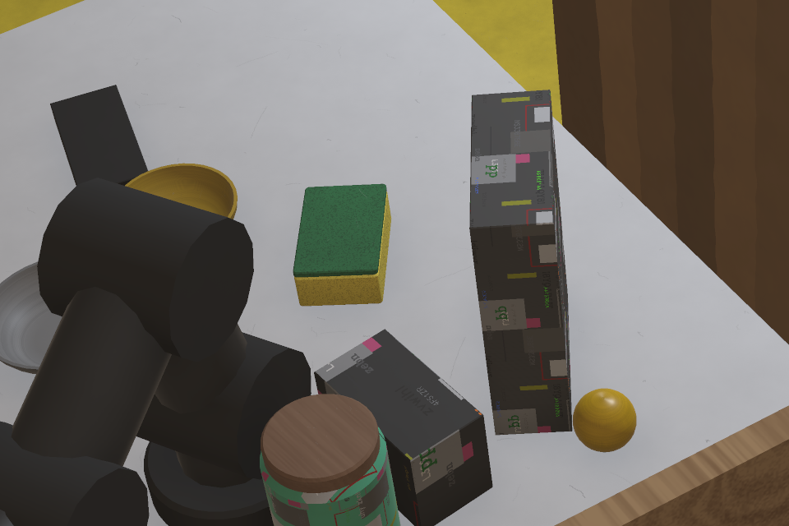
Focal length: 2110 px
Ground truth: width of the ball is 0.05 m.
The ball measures 0.05 m across.
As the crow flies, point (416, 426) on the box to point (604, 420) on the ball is 0.15 m.
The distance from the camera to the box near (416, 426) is 1.63 m.
